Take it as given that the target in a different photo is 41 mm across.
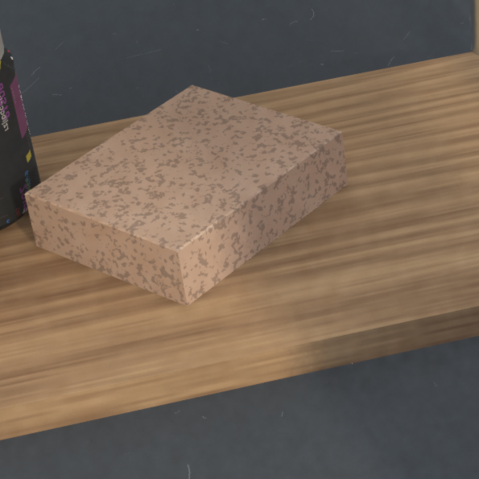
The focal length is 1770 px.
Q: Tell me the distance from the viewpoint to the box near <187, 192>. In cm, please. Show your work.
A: Real span: about 13.8 cm
Opposite edges: (82, 264), (305, 120)
Apparent span = sqrt((305 - 82)^2 + (264 - 120)^2) = 265 px
Depth = focal length * real span / apparent span = 1770 * 13.8 / 265 = 92.2 cm
